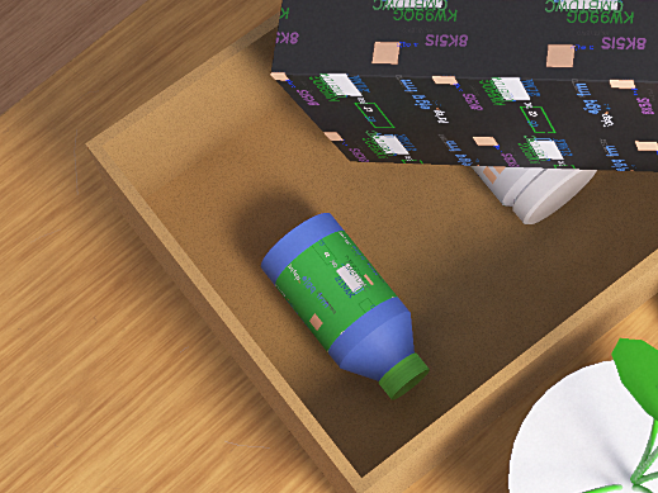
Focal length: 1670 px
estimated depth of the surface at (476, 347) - 1.07 m.
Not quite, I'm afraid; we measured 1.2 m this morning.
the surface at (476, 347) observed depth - 1.2 m.
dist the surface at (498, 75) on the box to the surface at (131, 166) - 0.29 m.
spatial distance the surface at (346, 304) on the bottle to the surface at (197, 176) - 0.17 m.
